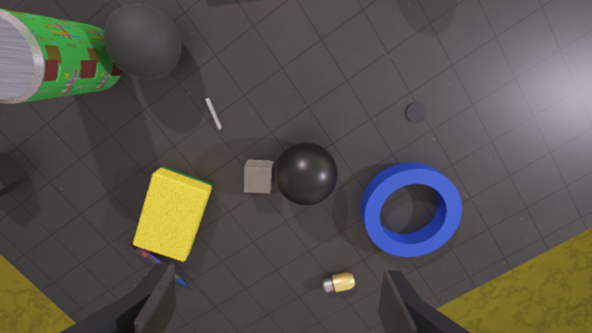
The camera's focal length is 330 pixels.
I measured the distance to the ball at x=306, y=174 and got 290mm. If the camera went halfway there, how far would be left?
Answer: 145mm.
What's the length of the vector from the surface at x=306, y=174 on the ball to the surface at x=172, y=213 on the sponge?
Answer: 150mm.
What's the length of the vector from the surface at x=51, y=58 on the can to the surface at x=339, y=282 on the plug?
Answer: 331mm.
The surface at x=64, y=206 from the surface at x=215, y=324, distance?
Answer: 222mm.
